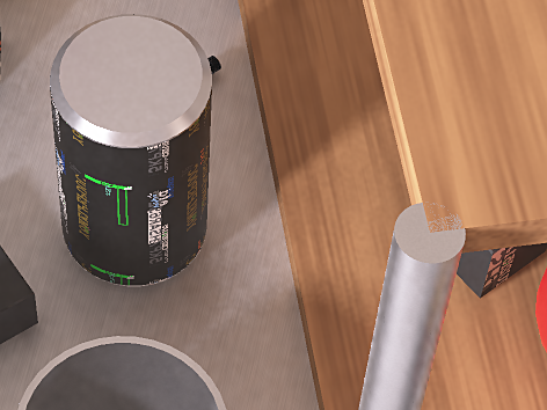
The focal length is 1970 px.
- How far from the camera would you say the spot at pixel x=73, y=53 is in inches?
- 31.5 in
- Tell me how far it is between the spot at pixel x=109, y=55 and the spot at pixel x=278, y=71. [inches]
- 5.8 in
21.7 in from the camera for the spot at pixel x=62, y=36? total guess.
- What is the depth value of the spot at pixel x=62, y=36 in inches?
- 37.6 in
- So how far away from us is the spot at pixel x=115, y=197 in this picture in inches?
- 32.2 in
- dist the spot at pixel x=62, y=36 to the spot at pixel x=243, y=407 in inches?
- 8.5 in
